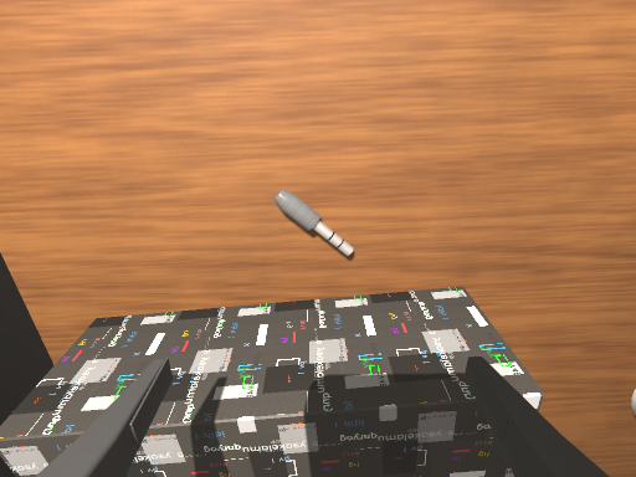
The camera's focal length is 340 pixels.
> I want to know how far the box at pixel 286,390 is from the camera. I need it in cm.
16.2 cm
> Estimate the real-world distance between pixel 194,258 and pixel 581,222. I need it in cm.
24.1 cm
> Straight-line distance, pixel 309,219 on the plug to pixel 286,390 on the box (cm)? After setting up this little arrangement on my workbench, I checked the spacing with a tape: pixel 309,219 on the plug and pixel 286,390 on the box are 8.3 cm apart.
8.3 cm
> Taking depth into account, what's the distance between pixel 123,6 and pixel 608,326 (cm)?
33 cm
